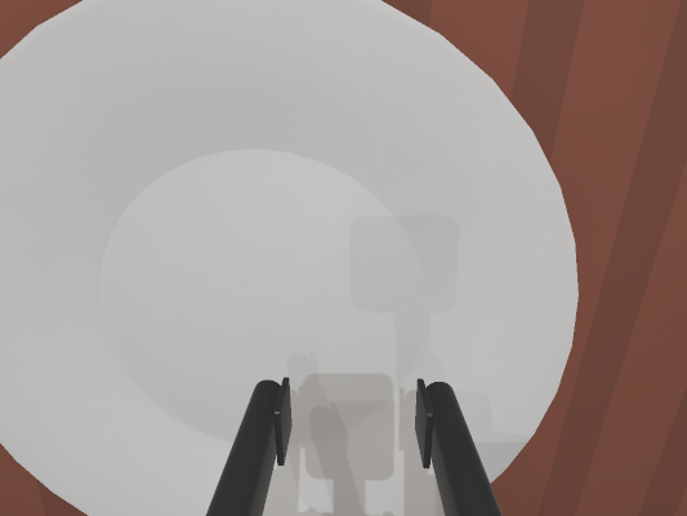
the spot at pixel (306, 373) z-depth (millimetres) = 176
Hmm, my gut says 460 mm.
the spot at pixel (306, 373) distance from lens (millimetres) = 176
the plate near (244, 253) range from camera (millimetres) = 157
